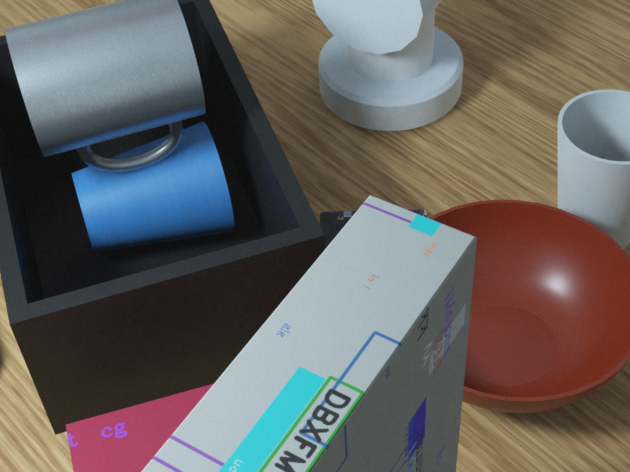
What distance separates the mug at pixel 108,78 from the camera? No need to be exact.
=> 69 centimeters
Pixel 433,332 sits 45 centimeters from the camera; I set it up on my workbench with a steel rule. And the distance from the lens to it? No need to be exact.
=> 45 centimeters
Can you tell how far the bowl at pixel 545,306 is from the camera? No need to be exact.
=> 80 centimeters
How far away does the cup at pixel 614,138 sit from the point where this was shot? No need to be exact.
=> 83 centimeters
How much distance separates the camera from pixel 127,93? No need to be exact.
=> 72 centimeters
